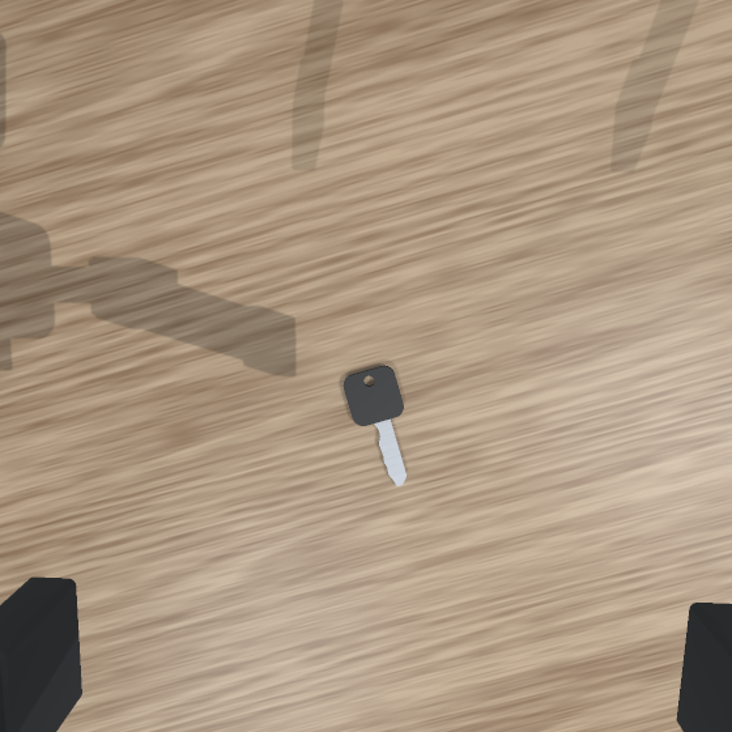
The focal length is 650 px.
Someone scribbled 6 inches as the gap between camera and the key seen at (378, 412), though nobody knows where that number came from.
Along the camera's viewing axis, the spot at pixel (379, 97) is 9 inches out.
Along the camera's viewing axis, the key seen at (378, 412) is 10 inches out.
